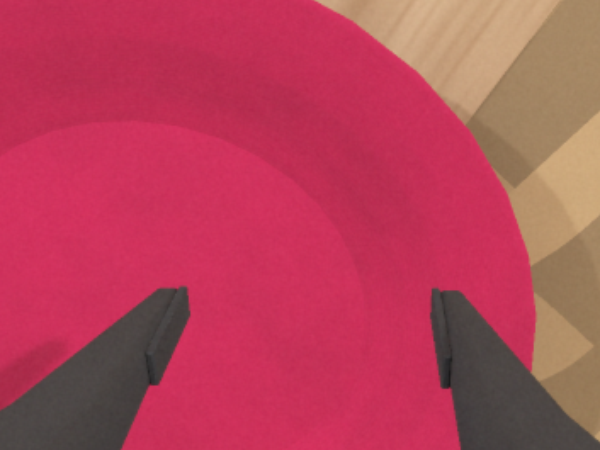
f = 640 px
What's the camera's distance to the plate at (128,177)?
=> About 21 centimetres
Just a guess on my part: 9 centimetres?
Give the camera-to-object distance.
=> About 21 centimetres
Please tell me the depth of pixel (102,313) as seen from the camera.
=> About 24 centimetres
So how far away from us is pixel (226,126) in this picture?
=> About 20 centimetres
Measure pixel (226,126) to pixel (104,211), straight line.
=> About 5 centimetres
